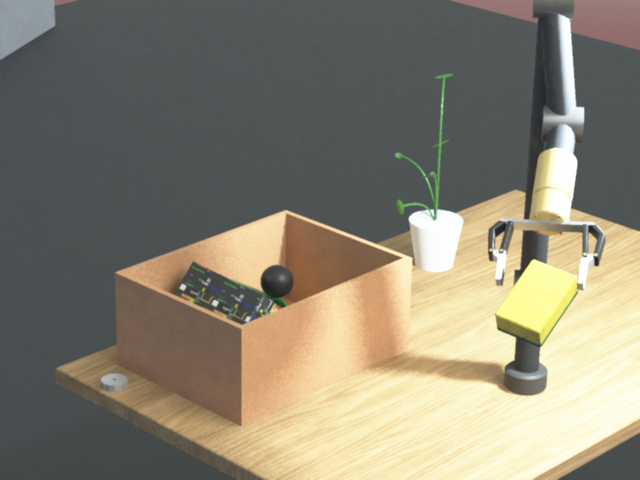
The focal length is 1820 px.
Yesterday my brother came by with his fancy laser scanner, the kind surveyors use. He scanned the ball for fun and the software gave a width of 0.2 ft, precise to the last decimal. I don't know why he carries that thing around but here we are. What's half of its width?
0.1 ft

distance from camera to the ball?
11.1 ft

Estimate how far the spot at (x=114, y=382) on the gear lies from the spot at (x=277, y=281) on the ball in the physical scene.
1.2 ft

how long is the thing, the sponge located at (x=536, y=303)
0.4 ft

